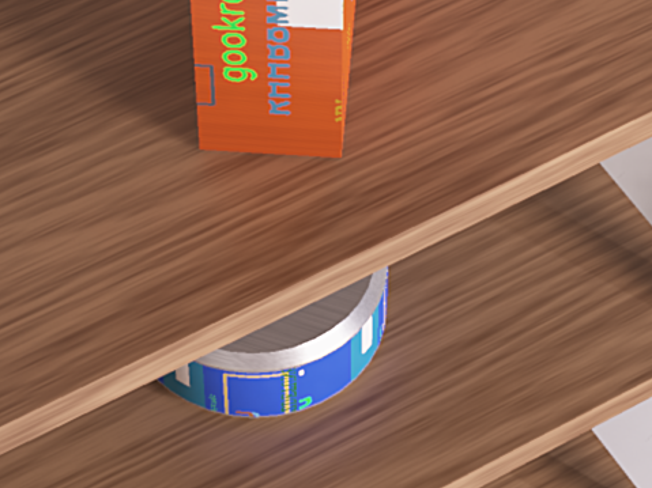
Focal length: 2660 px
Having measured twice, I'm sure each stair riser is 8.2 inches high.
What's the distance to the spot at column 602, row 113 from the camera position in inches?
29
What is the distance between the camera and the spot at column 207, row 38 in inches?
27.1
